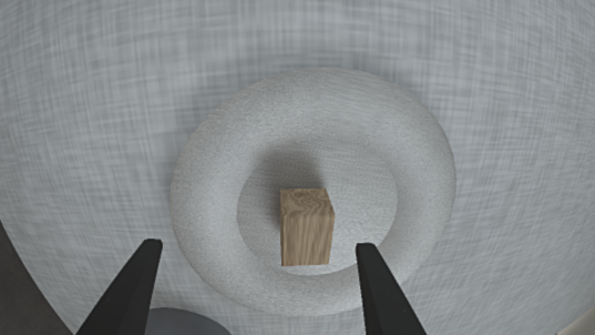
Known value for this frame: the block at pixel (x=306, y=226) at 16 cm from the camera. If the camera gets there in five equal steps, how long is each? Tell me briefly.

That would be 3.2 cm.

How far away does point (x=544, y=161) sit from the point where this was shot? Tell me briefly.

The range from the camera to point (x=544, y=161) is 20.8 cm.

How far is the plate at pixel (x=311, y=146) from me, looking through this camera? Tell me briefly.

Seen from the camera, the plate at pixel (x=311, y=146) lies at a depth of 17.7 cm.

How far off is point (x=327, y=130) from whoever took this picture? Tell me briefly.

Point (x=327, y=130) sits 17.1 cm from the camera.

